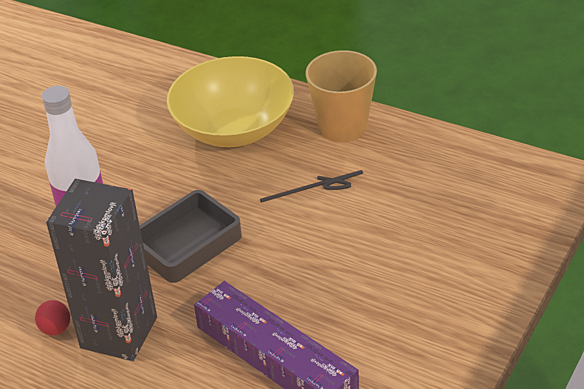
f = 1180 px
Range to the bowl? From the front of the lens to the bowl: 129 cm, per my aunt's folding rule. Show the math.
Depth: about 129.0 cm (from the question)
No estimate is needed, so the answer is 129.0 cm.
